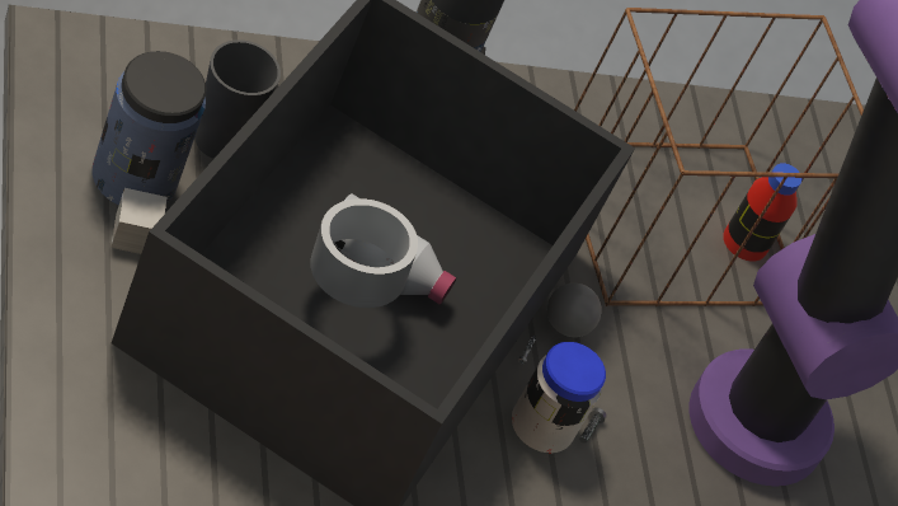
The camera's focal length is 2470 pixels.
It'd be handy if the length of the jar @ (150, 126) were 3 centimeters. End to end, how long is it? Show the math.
Distance from the camera ≈ 231.3 cm
Edge pixels: (129, 188), (174, 53)
Span in pixels = sqrt((174 - 129)^2 + (188 - 53)^2) = 142 px
Actual span = distance from the camera * span in pixels / focal length = 231.3 * 142 / 2470 = 13.3 cm
